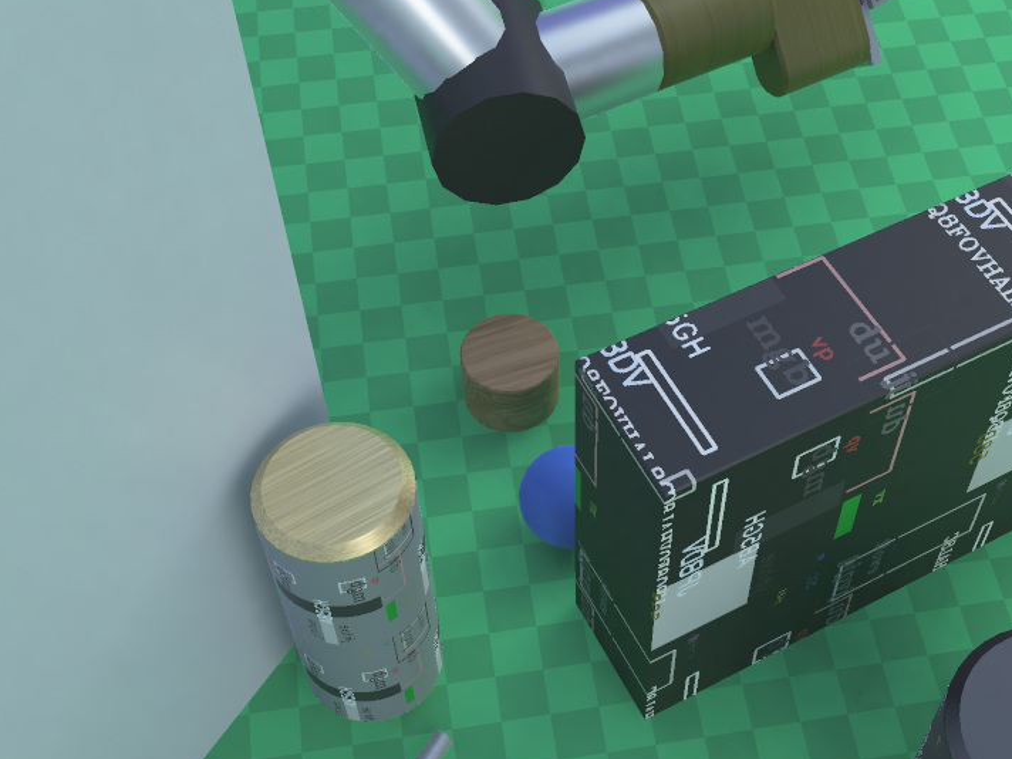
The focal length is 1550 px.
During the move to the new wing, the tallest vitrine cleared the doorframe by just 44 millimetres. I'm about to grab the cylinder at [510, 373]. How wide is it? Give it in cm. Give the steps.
Distance ≈ 65.2 cm
Opposite edges: (462, 373), (557, 373)
Apparent size = 557 - 462 = 95 px
Actual size = distance × apparent size / focal length = 65.2 × 95 / 1550 = 4.0 cm
